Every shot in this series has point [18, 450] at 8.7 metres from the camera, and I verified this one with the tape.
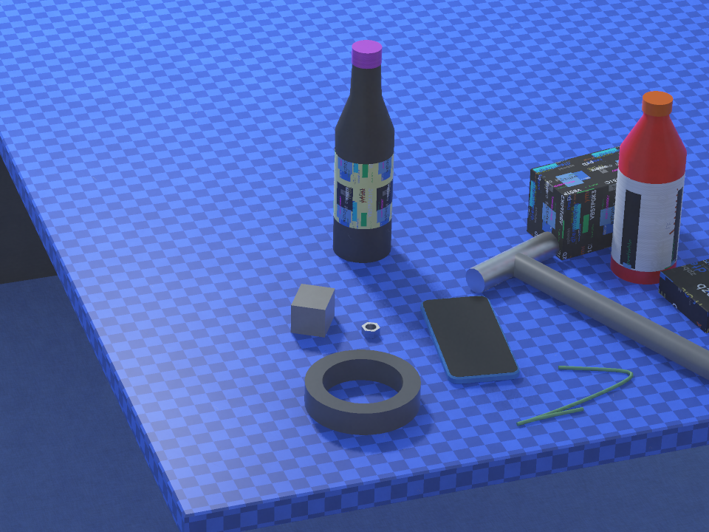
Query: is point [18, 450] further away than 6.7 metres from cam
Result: Yes
